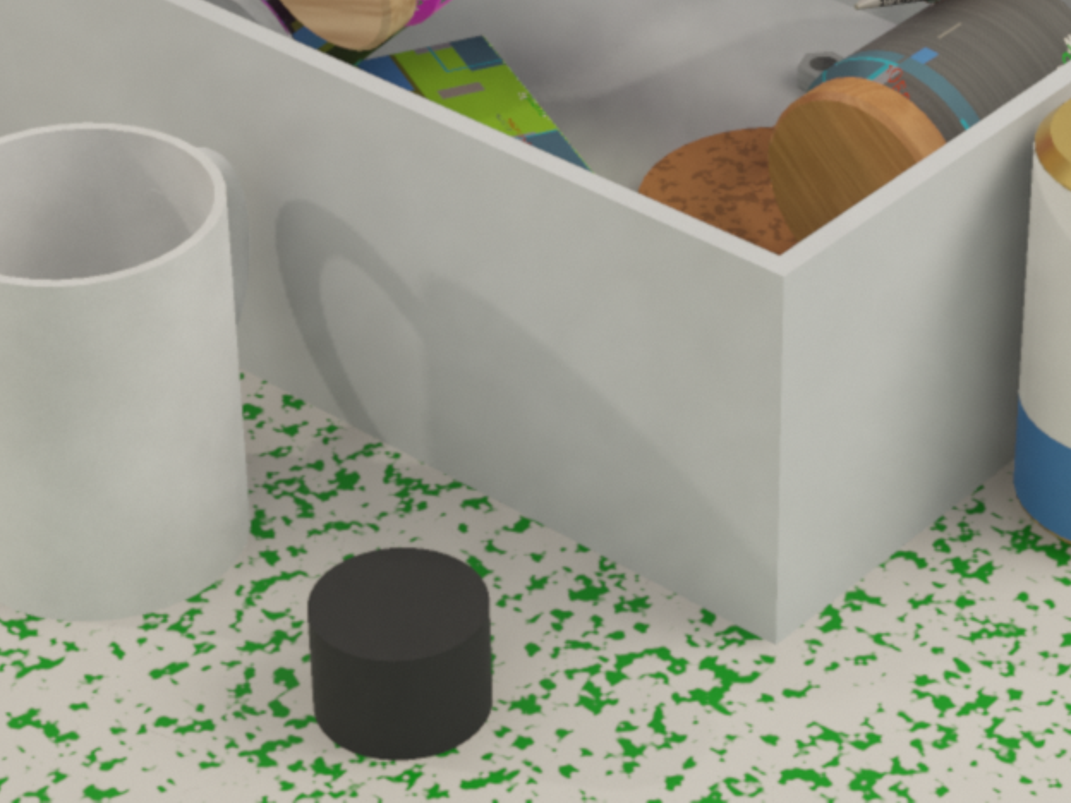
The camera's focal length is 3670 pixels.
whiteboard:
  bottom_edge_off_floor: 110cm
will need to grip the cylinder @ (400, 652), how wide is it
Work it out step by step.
Distance ≈ 95.1 cm
Edge pixels: (310, 657), (490, 651)
Size in pixels = sqrt((490 - 310)^2 + (657 - 651)^2) = 180 px
Real size = distance * size in pixels / focal length = 95.1 * 180 / 3670 = 4.7 cm
